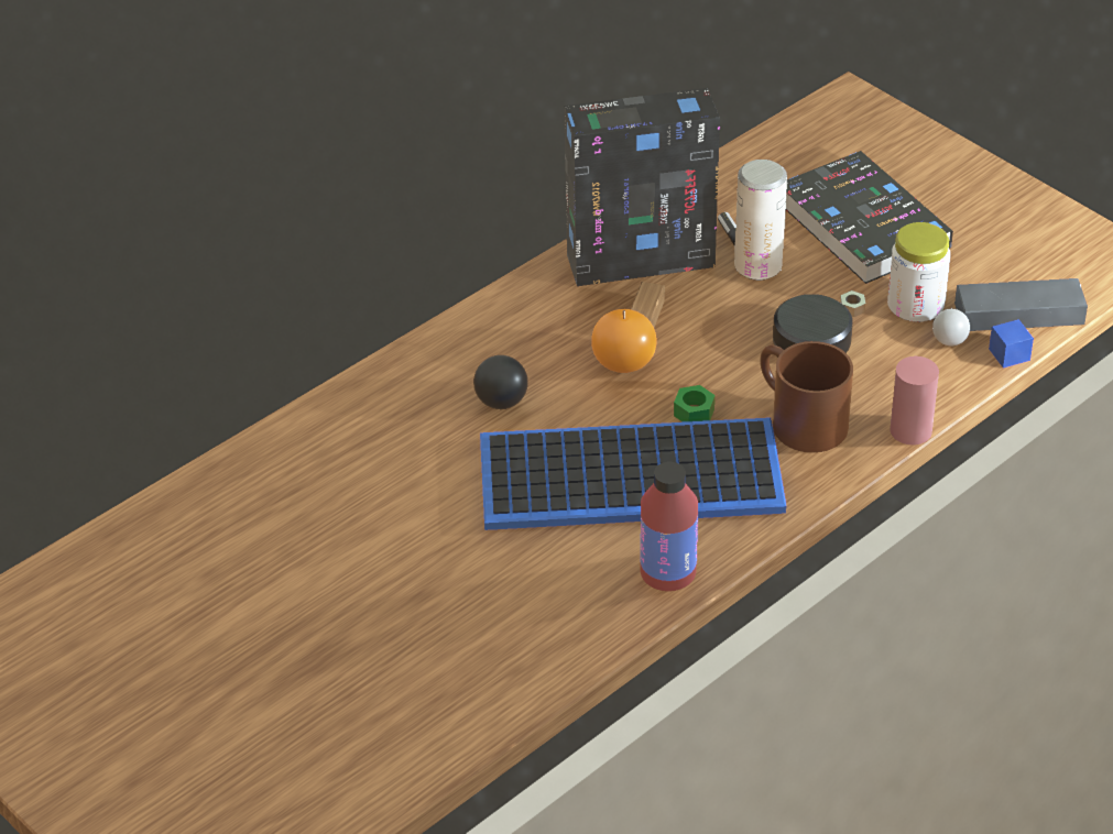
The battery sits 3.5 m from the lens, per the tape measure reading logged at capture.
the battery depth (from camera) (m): 3.5
